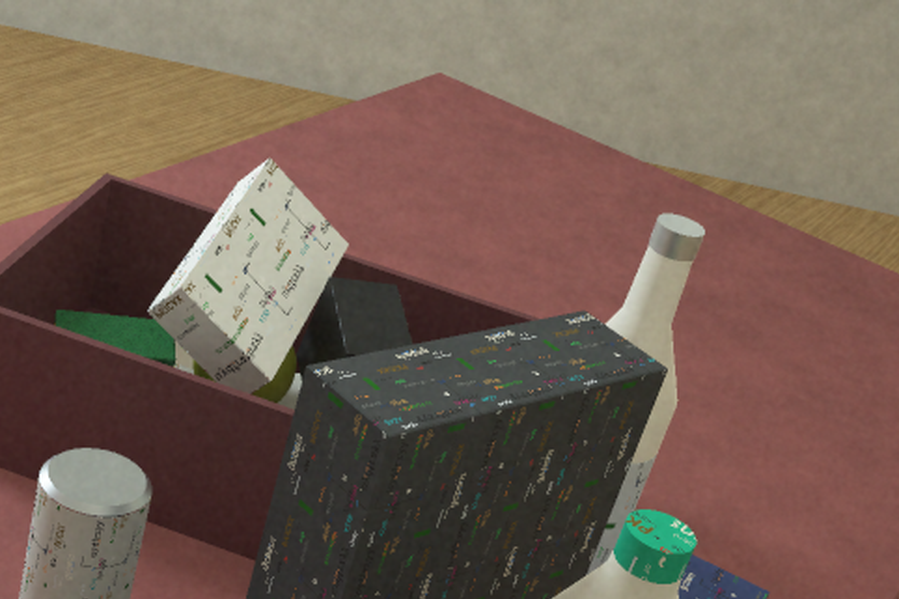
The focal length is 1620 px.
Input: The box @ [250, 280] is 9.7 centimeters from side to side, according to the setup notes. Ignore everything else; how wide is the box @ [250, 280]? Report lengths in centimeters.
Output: 9.7
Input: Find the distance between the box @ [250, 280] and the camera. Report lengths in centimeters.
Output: 117.2
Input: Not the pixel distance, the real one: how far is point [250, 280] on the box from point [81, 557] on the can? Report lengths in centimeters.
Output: 29.1
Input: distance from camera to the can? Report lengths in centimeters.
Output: 96.9
